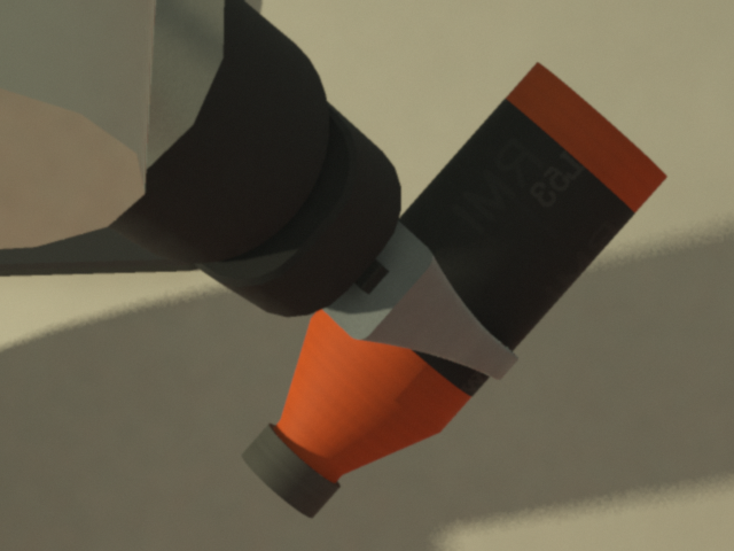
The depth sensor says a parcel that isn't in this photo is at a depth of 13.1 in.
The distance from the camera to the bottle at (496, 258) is 34.2 in.
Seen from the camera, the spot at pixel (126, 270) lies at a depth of 48.3 in.
